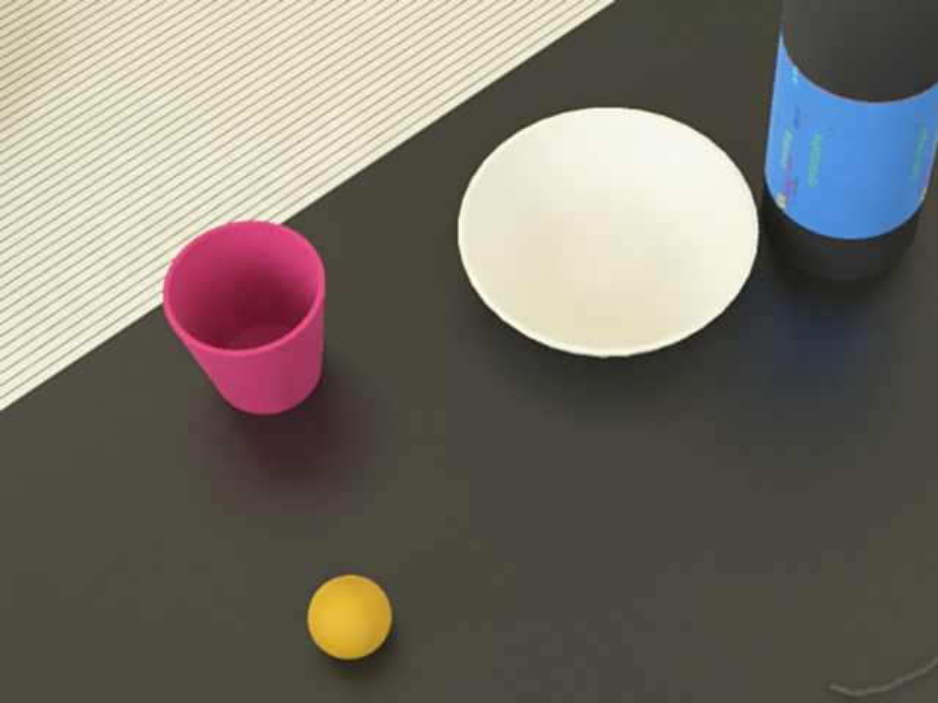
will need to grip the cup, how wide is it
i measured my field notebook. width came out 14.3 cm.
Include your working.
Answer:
Distance from the camera ≈ 94.8 cm
Edge pixels: (167, 317), (323, 317)
Size in the image = 323 - 167 = 156 px
Focal length ≈ 1910 px
Actual size = distance from the camera * size in the image / focal length = 94.8 * 156 / 1910 = 7.7 cm
